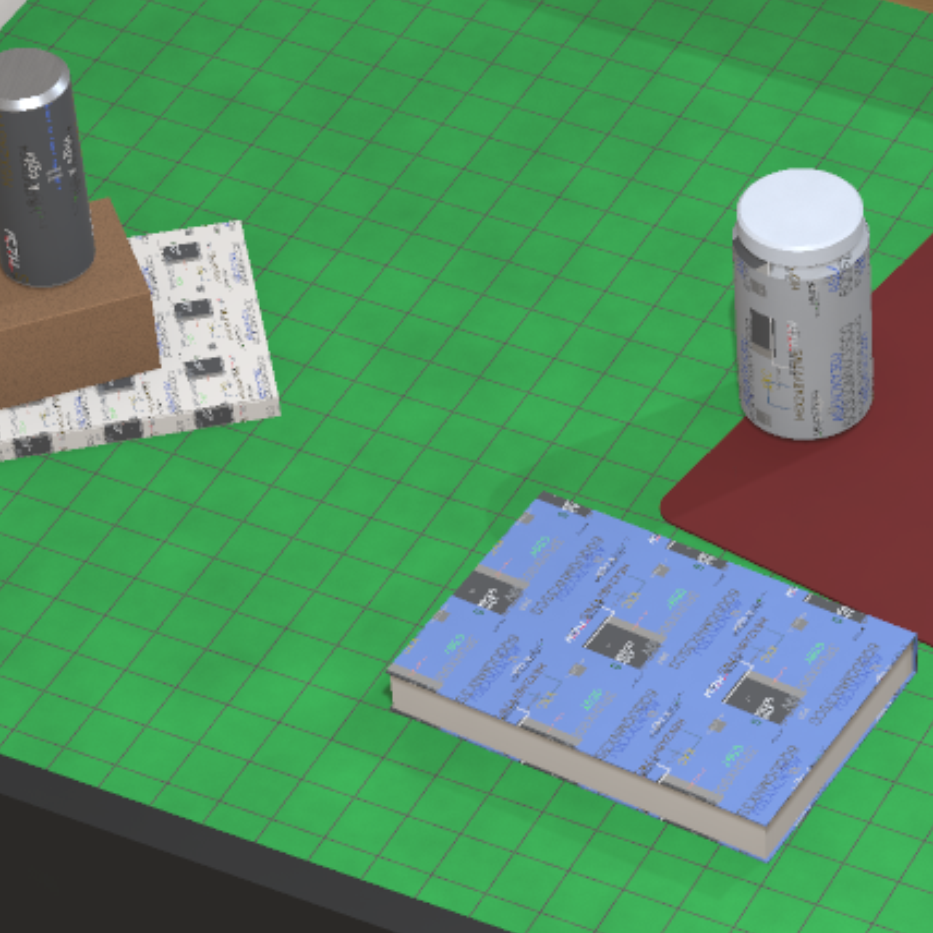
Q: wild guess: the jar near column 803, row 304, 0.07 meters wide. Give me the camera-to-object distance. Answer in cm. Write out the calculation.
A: True size ≈ 7.3 cm
Edge pixels: (734, 306), (869, 301)
Size in the image = √((869 - 734)² + (306 - 301)²) = 135 px
Focal length ≈ 5650 px
Depth = focal length × true size / size in the image = 5650 × 7.3 / 135 = 305.5 cm
